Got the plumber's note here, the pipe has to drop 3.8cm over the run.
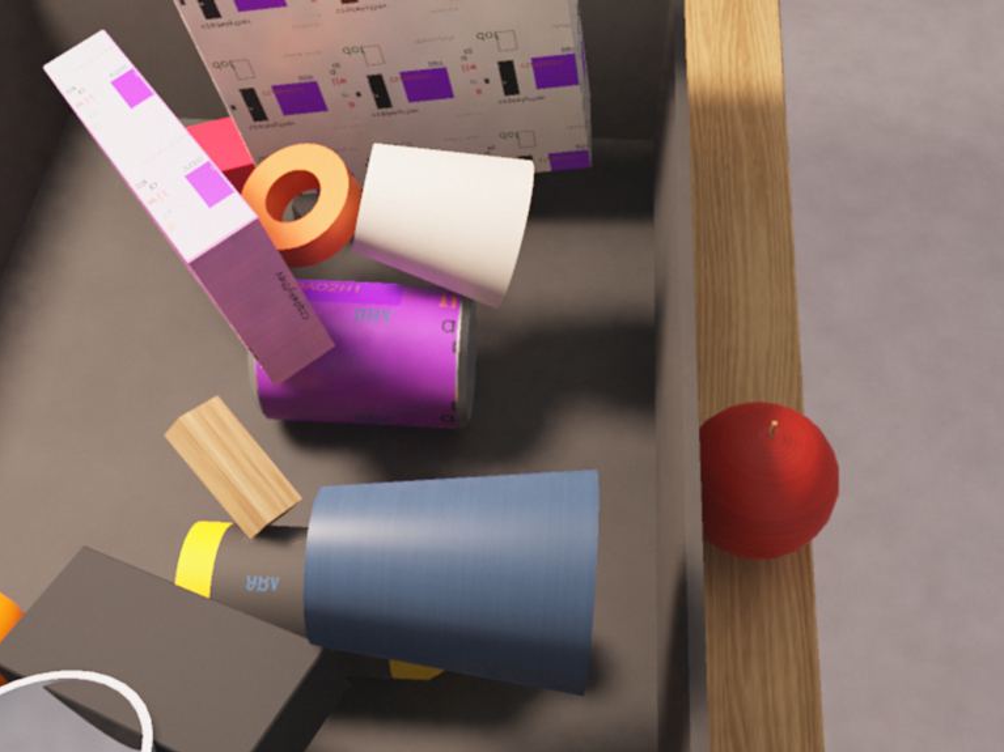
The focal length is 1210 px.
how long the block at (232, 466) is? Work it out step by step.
Distance from the camera ~ 52.8 cm
Edge pixels: (189, 413), (277, 520)
Apparent span = sqrt((277 - 189)**2 + (520 - 413)**2) = 139 px
Physical span = distance from the camera * apparent span / focal length = 52.8 * 139 / 1210 = 6.1 cm
